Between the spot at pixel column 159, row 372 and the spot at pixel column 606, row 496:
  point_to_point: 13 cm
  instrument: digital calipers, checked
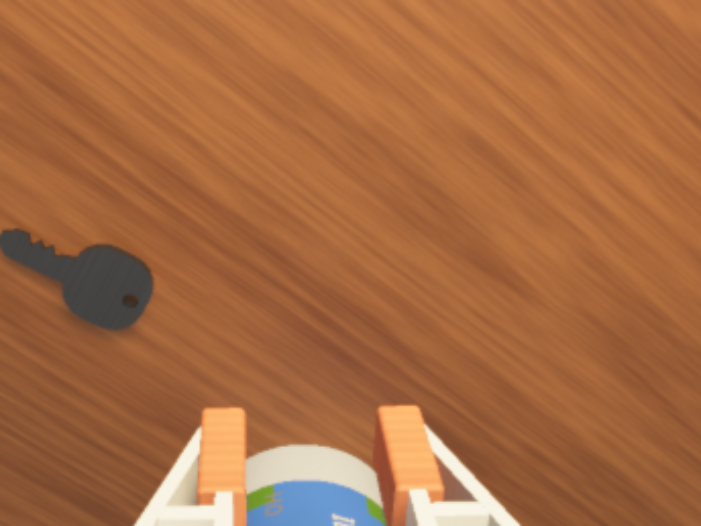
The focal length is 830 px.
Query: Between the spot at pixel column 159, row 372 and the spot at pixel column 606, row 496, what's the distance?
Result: Using the given value, 13 cm.
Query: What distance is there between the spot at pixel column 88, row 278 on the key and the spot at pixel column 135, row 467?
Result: 6 cm
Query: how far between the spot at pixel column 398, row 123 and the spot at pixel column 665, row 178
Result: Straight line: 6.4 cm.
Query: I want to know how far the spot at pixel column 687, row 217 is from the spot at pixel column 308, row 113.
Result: 9.4 cm
